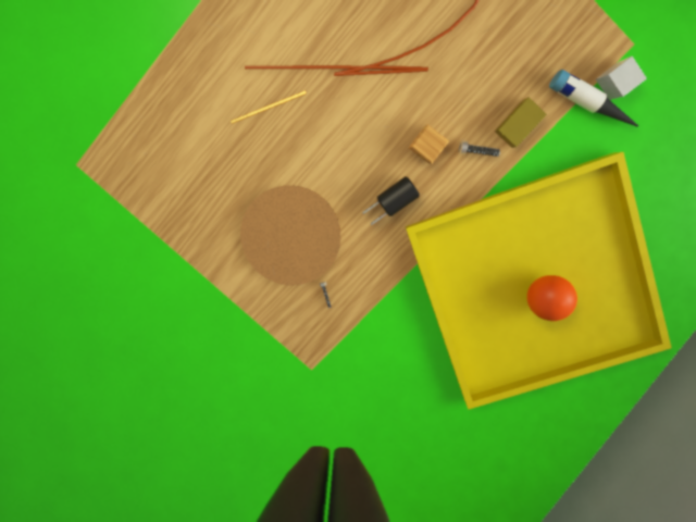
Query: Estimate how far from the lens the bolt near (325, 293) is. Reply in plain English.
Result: The camera sees the bolt near (325, 293) at a depth of 44.9 cm.
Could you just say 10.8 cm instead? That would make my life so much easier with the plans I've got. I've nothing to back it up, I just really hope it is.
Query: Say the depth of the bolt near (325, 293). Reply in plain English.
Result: The camera sees the bolt near (325, 293) at a depth of 44.9 cm.
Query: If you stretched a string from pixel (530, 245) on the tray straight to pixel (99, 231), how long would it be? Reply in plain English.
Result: Taking depth into account, pixel (530, 245) on the tray and pixel (99, 231) are 42.2 cm apart.
